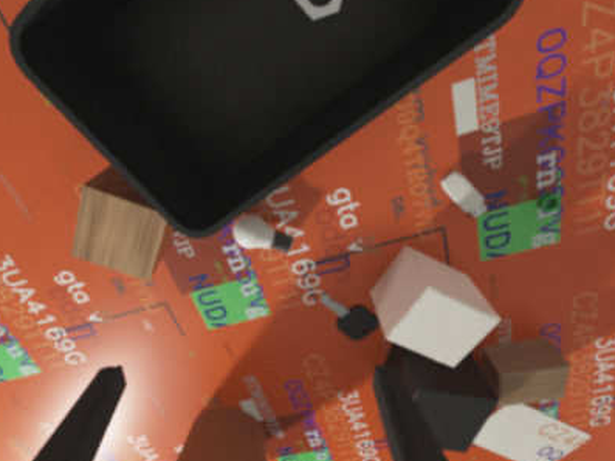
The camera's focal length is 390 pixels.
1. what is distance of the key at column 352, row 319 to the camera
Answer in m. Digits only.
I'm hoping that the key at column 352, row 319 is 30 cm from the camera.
0.259
